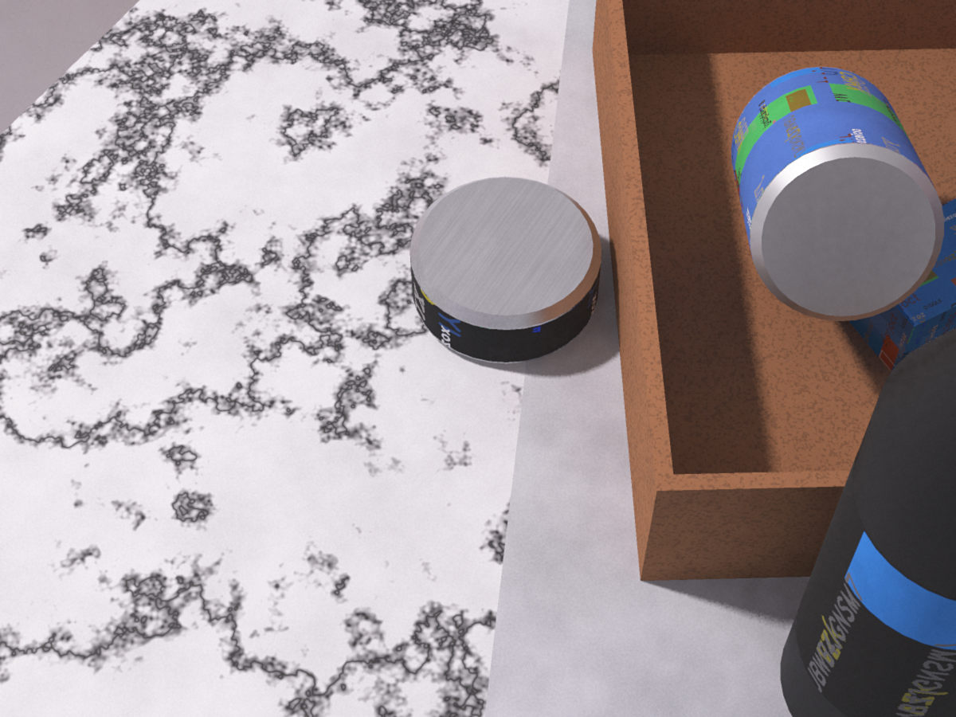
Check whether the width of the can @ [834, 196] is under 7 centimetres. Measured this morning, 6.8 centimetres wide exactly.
Yes.
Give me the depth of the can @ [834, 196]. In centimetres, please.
About 58.5 centimetres.
